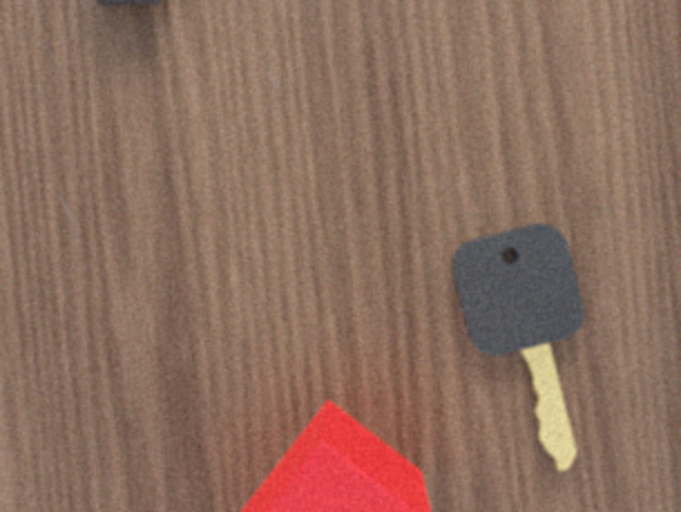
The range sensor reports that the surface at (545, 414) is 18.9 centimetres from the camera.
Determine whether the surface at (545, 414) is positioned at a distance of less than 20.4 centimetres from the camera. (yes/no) Yes
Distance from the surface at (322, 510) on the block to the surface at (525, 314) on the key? 5.5 centimetres
